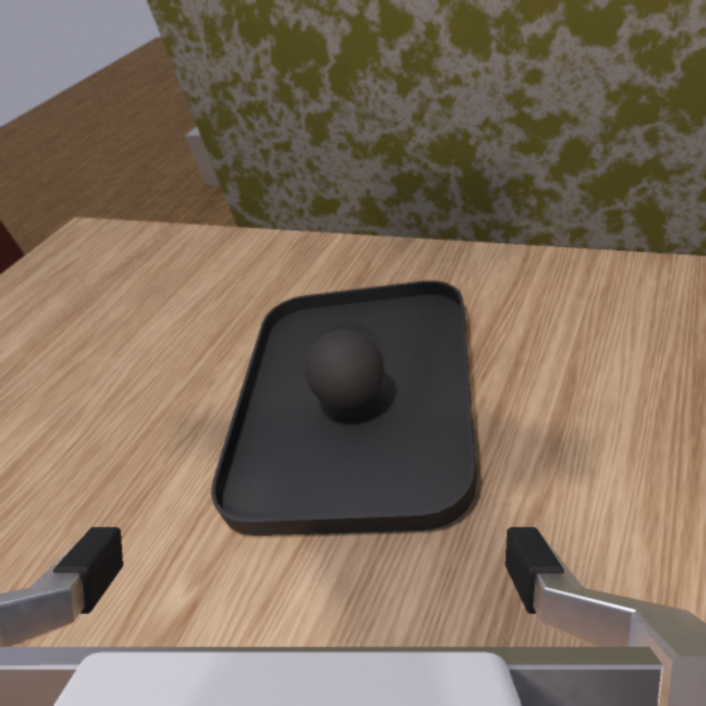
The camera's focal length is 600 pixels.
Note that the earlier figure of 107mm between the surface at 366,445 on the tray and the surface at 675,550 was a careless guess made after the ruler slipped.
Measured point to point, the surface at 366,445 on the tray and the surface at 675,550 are 191mm apart.
